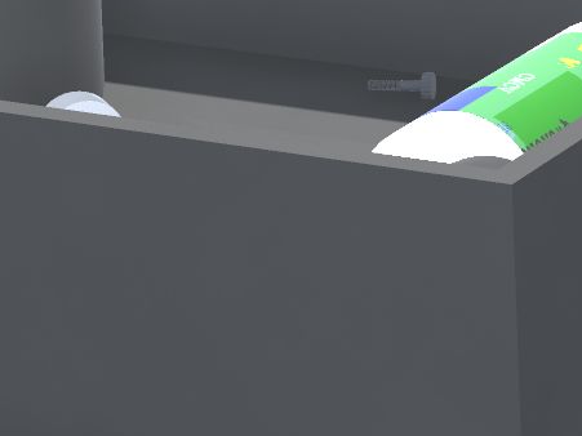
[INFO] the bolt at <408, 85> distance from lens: 1542 mm.
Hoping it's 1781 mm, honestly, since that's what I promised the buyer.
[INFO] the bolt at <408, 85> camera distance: 1542 mm.
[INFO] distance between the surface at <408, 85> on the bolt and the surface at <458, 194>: 439 mm.
